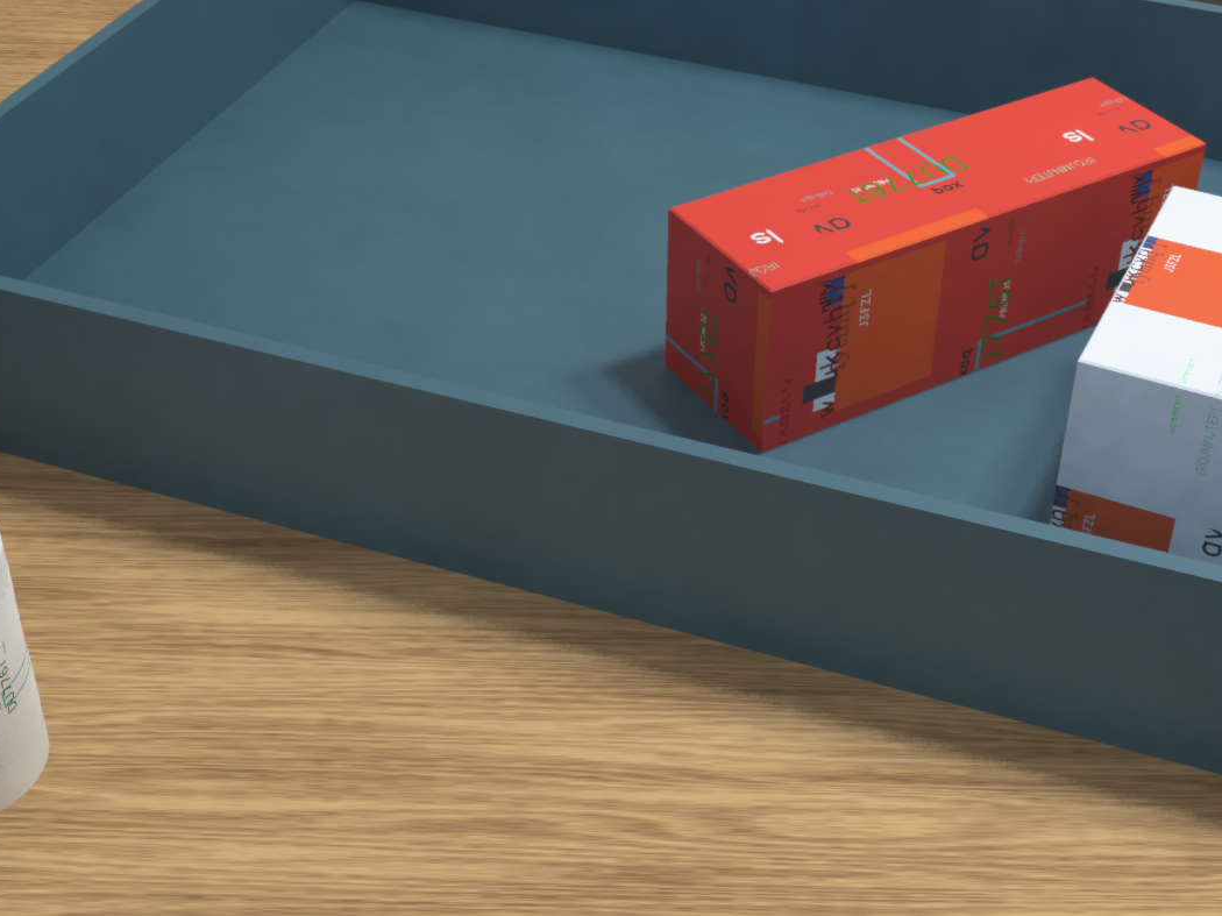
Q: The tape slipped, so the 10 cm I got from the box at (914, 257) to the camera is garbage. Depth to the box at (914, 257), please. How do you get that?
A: Physical size ≈ 9.6 cm
Edges: (898, 137), (971, 372)
Size in pixels = √((971 - 898)² + (372 - 137)²) = 246 px
Focal length ≈ 2010 px
Distance from the camera = focal length × physical size / size in pixels = 2010 × 9.6 / 246 = 78.4 cm
